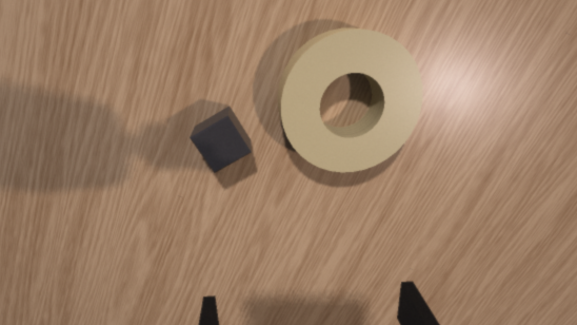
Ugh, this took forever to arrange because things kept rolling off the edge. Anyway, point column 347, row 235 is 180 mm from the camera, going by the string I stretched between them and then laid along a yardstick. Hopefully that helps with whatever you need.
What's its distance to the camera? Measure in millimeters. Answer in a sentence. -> The stated value is 180 mm.
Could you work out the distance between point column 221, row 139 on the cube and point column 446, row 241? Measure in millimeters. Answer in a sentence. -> It comes to 128 mm.
